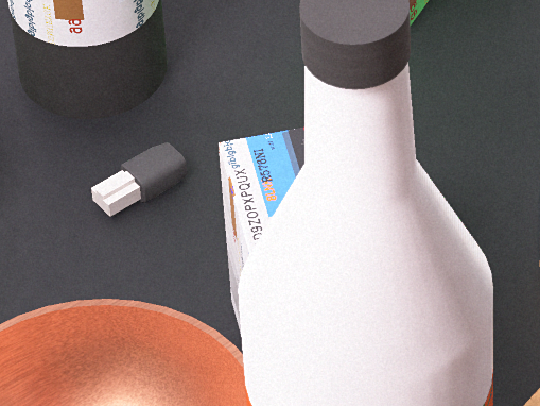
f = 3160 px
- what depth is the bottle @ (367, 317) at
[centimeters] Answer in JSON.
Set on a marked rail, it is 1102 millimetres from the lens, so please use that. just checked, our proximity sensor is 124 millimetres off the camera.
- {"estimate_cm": 110.2}
